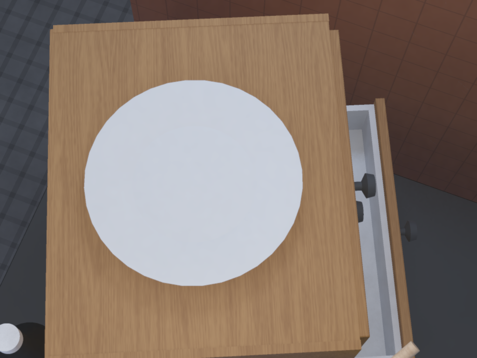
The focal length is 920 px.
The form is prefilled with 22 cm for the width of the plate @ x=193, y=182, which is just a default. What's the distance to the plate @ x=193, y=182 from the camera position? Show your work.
True size ≈ 22.1 cm
Edges: (84, 182), (302, 182)
Size in the image = 302 - 84 = 218 px
Depth = focal length · true size / size in the image = 920 · 22.1 / 218 = 93.3 cm
